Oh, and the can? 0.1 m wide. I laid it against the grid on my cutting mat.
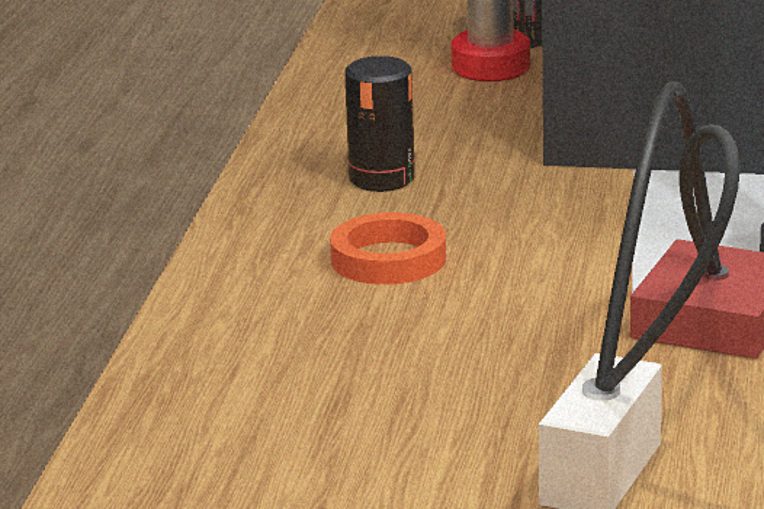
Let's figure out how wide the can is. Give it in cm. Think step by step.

Physical size = 10.0 cm (your figure)
So the width is 10.0 cm.
